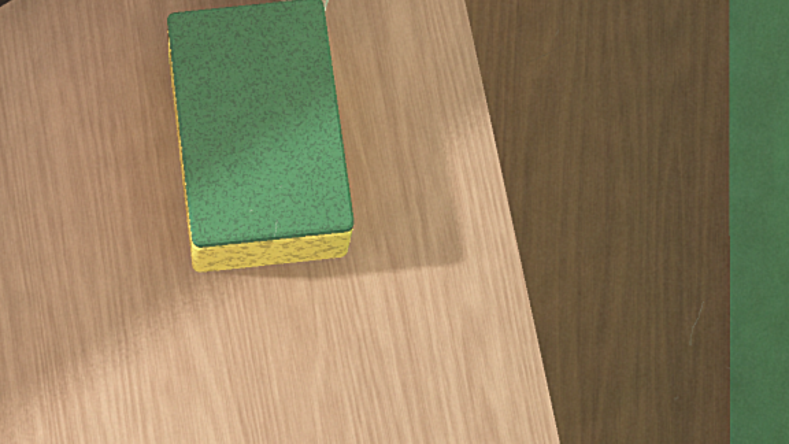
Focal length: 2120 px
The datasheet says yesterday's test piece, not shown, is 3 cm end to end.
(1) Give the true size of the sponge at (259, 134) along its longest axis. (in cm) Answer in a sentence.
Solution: Along its longest axis, the sponge at (259, 134) measures 9.4cm.
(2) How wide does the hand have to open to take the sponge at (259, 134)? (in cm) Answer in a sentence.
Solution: The width of the sponge at (259, 134) is 5.8cm.
